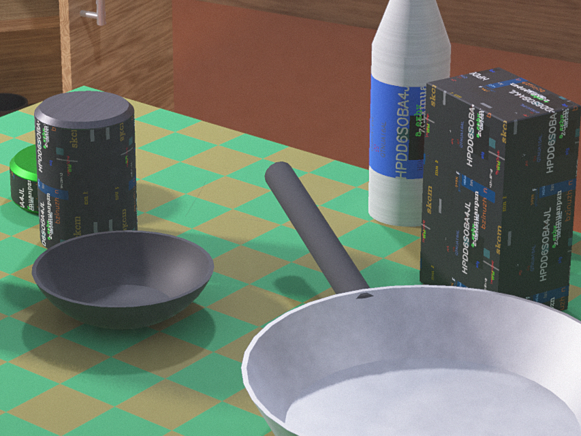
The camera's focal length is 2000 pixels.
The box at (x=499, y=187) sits 1.35 meters from the camera.
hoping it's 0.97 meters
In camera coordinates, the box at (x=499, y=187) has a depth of 1.35 meters.
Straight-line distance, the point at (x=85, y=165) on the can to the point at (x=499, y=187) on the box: 0.31 meters.
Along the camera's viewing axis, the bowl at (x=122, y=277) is 1.45 meters out.
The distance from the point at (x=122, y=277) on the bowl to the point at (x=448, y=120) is 0.26 meters.
